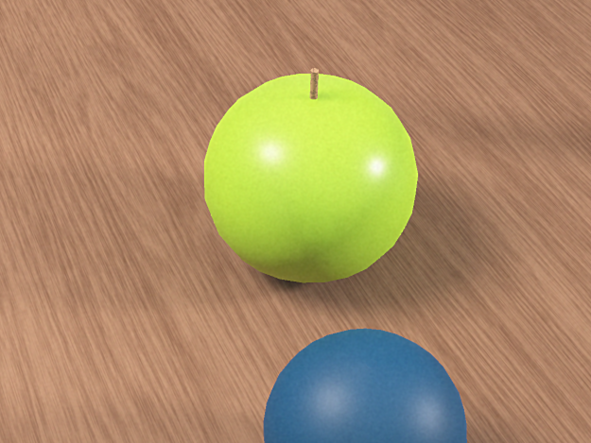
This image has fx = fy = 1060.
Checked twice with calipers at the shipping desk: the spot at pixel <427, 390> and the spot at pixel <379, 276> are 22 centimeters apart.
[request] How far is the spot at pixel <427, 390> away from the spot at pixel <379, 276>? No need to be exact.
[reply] 22 centimeters.
